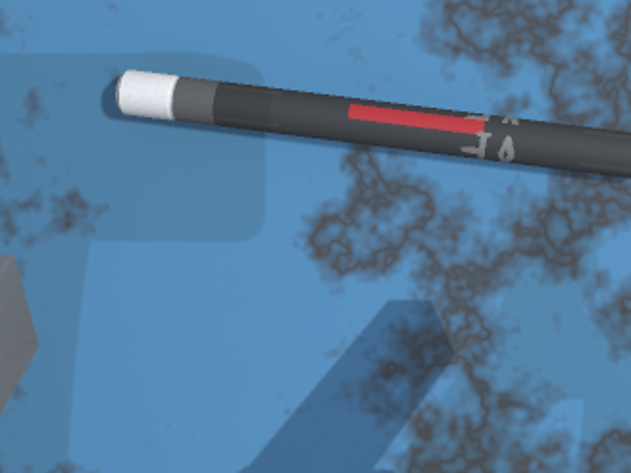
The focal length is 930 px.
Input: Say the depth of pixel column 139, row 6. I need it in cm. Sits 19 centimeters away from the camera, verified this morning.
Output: 19
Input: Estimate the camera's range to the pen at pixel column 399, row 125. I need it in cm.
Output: 17.3
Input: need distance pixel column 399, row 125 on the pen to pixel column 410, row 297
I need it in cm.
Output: 3.4
